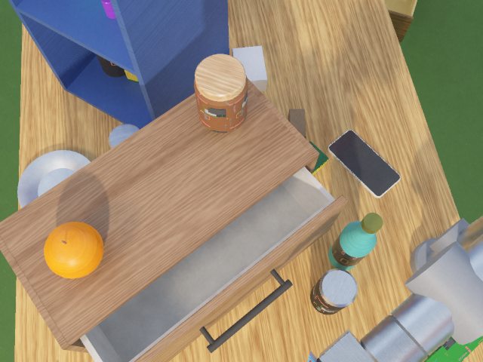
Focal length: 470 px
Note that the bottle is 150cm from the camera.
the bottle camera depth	150cm
